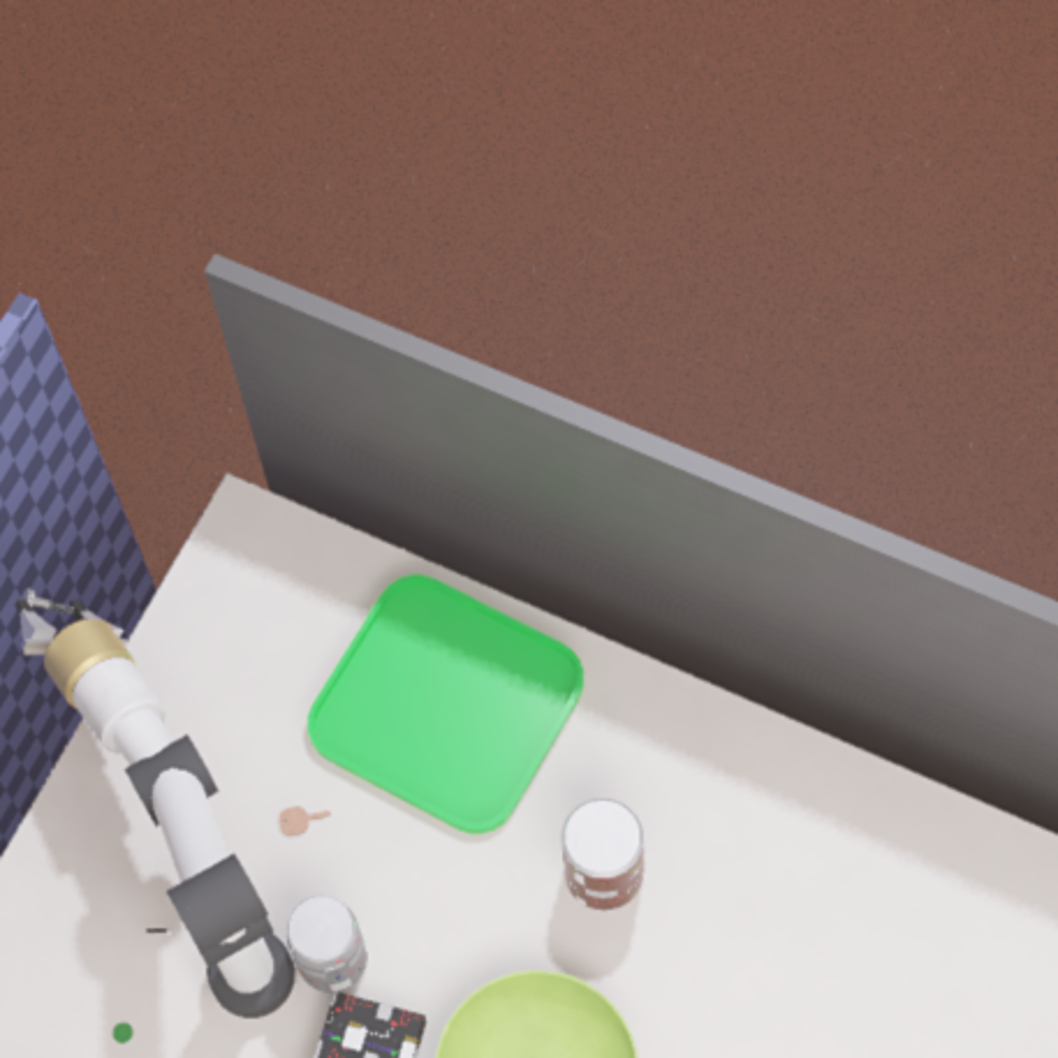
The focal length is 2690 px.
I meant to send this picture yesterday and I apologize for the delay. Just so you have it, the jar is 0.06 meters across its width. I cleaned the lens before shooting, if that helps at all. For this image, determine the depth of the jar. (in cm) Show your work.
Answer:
True size = 6.0 cm (from the question)
Endpoints: (293, 957), (359, 931)
Apparent size = √((359 - 293)² + (957 - 931)²) = 71 px
Distance from the camera = focal length × true size / apparent size = 2690 × 6.0 / 71 = 227.3 cm
